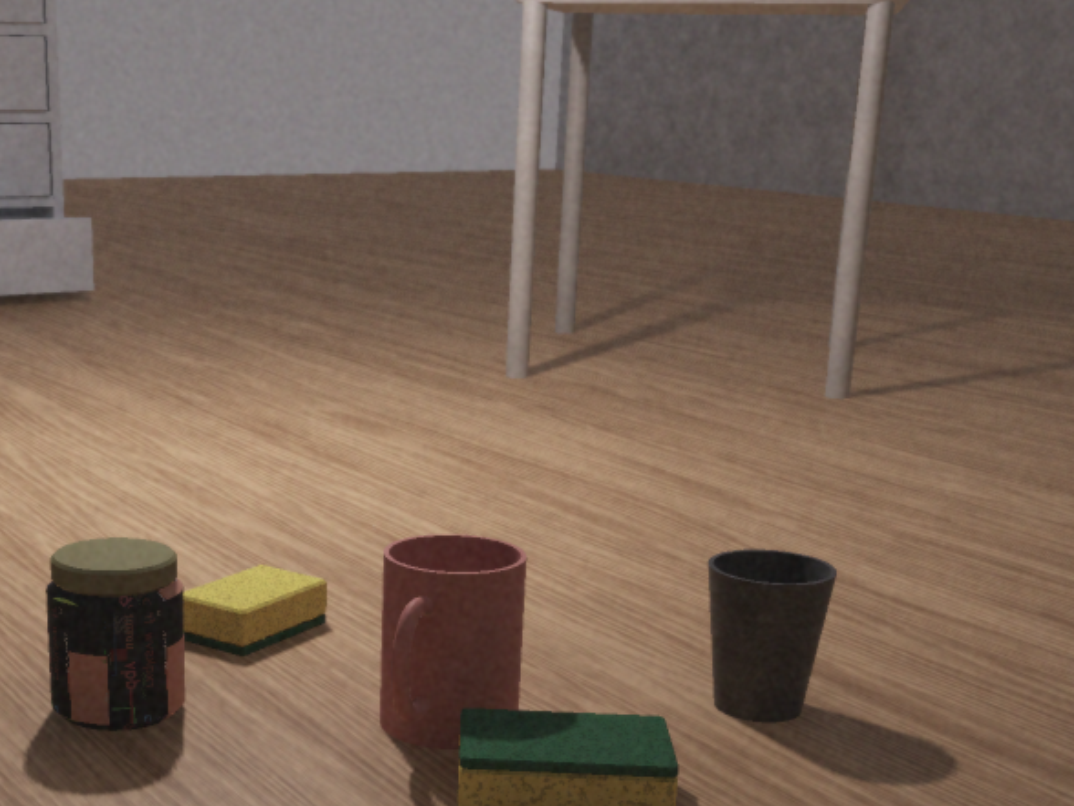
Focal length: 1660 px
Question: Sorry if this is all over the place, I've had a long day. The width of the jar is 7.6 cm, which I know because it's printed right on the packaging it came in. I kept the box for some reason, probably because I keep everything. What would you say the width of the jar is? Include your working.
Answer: Physical span = 7.6 cm, as given
There's nothing to calculate: the width is 7.6 cm.
